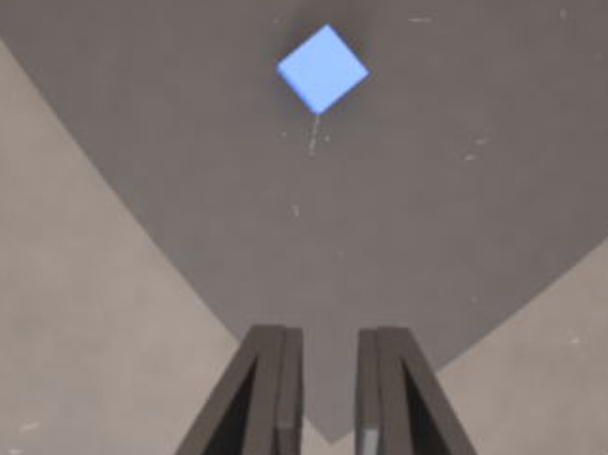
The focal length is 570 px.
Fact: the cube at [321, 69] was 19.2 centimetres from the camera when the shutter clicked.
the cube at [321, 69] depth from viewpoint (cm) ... 19.2
